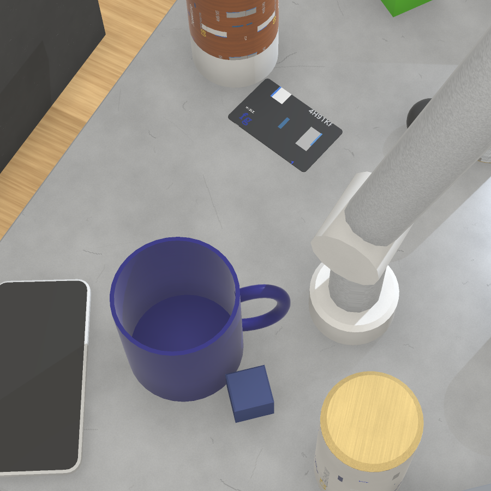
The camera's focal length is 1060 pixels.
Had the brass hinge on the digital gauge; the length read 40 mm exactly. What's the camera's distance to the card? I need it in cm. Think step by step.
Physical span ≈ 8.4 cm
Edges: (247, 97), (323, 152)
Span in pixels = √((323 − 247)² + (152 − 97)²) = 94 px
Distance from the camera = focal length × physical span ÷ span in pixels = 1060 × 8.4 ÷ 94 = 94.7 cm
